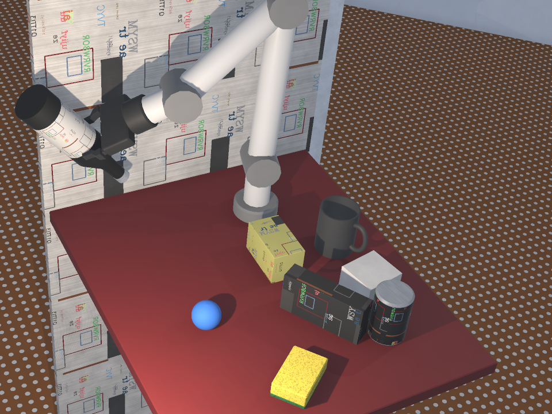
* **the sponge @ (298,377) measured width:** 0.07 meters
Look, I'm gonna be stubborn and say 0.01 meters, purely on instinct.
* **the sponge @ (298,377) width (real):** 0.07 meters
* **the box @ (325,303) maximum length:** 0.18 meters
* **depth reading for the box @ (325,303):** 1.82 meters
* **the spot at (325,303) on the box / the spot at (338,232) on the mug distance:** 0.2 meters
